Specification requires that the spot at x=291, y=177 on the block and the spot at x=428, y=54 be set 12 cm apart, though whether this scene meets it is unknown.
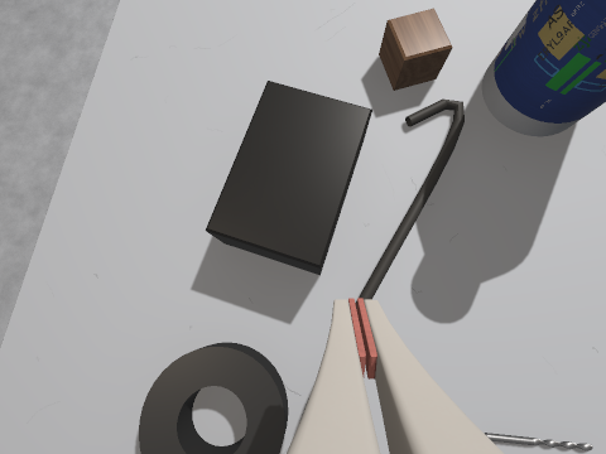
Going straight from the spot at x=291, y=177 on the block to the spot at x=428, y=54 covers 11 cm.
